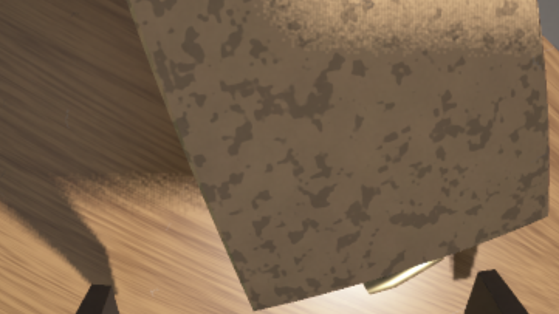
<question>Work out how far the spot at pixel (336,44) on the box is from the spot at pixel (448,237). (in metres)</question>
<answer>Close to 0.037m.</answer>
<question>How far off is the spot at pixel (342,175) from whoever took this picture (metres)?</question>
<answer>About 0.063m from the camera.</answer>
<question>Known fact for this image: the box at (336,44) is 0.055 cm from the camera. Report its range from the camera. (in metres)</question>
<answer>It looks closer to 0.055m, so I'd double-check that 0.055 cm.</answer>
